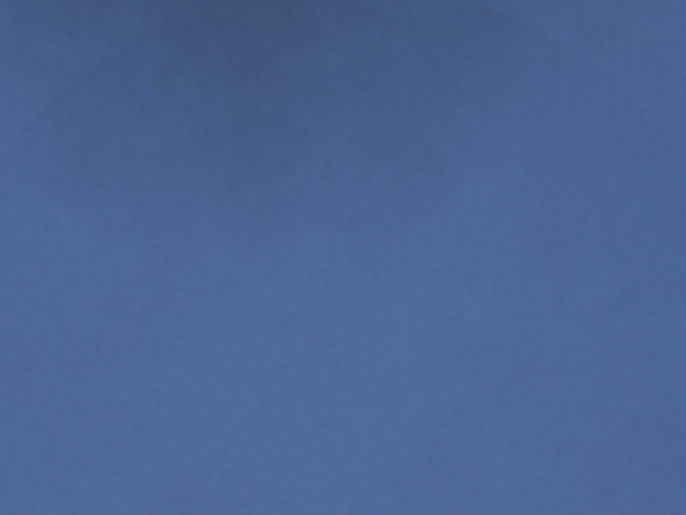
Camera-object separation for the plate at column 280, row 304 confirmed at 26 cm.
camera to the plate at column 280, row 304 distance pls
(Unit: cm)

26cm

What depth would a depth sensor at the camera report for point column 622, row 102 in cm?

approx. 25.8cm

